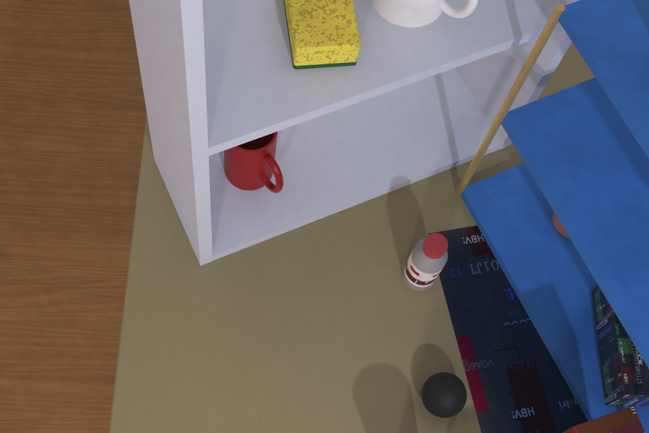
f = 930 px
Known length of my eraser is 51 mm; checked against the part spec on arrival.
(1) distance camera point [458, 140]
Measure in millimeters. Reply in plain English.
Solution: It's 1321 mm away.
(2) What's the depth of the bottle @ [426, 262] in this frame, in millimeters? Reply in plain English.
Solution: Estimated at 1164 mm.
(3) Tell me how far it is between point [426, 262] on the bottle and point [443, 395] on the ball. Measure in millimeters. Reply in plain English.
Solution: 164 mm
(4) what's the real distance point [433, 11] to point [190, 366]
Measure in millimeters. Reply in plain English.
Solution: It's about 528 mm.
